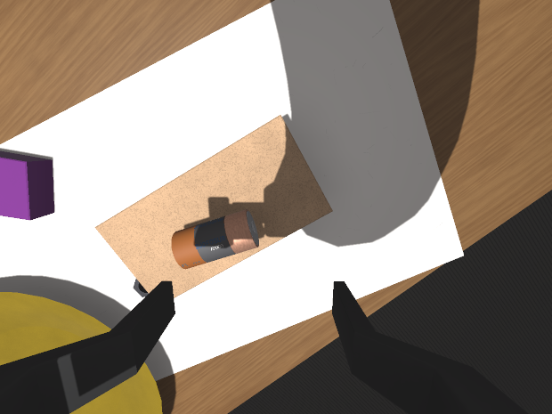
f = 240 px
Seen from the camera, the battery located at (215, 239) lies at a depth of 149 millimeters.
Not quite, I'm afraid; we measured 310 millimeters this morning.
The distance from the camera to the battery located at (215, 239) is 310 millimeters.
